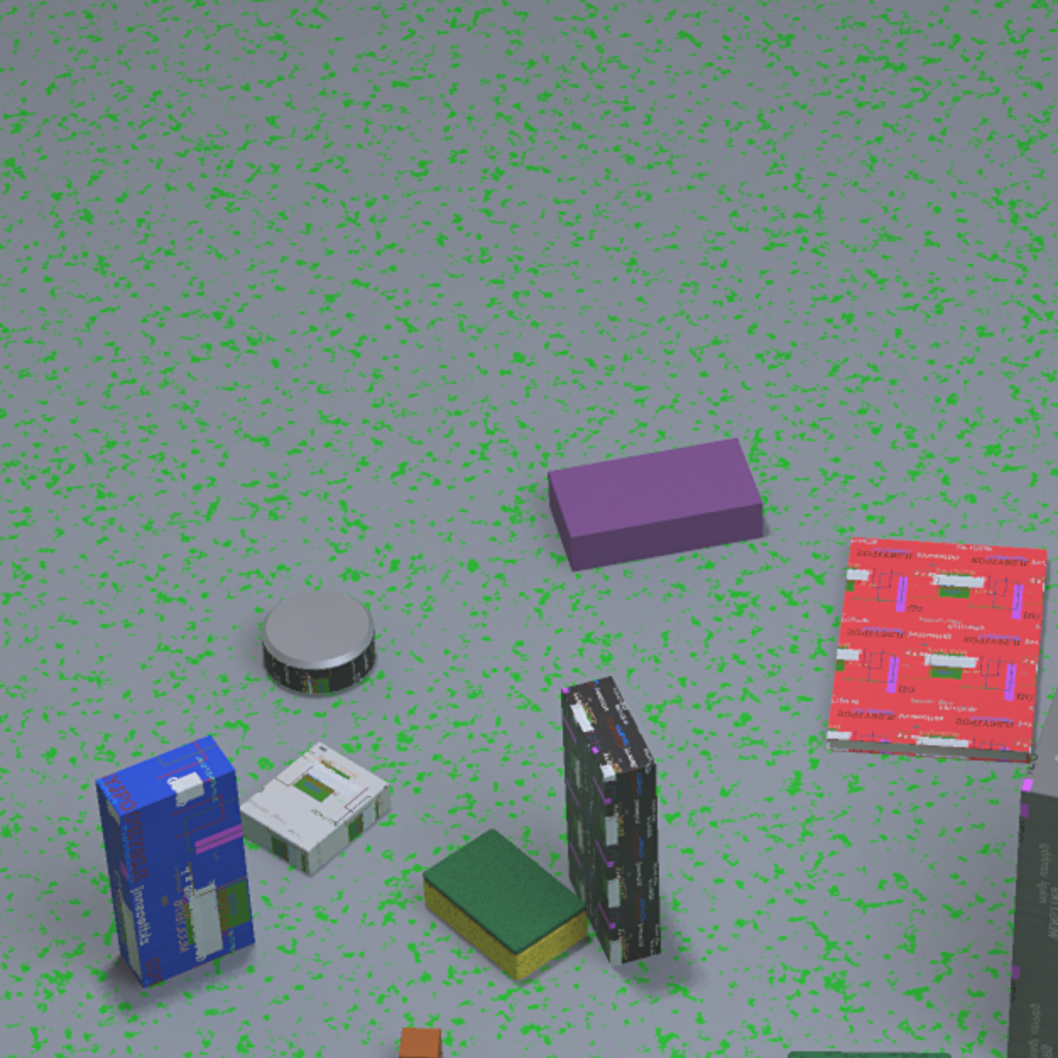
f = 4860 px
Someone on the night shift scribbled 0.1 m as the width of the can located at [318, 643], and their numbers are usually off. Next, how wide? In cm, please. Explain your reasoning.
Distance ≈ 362.7 cm
Opposite edges: (262, 647), (373, 637)
Size in the image = √((373 - 262)² + (647 - 637)²) = 111 px
Physical size = distance · size in the image / focal length = 362.7 · 111 / 4860 = 8.3 cm
